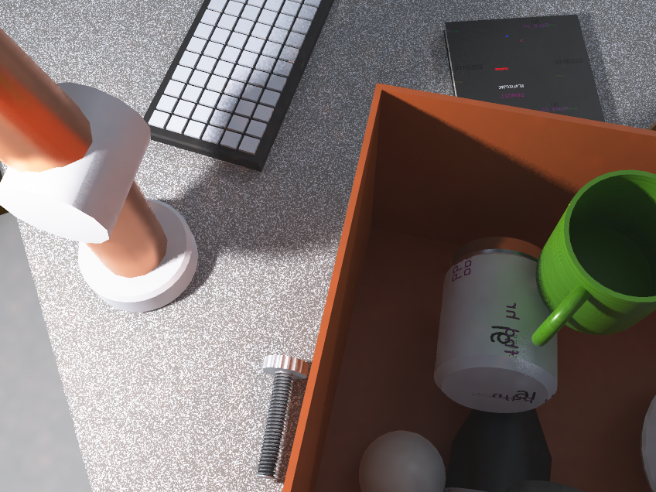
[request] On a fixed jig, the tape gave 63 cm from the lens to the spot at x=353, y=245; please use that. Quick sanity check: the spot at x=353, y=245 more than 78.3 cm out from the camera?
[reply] Nope
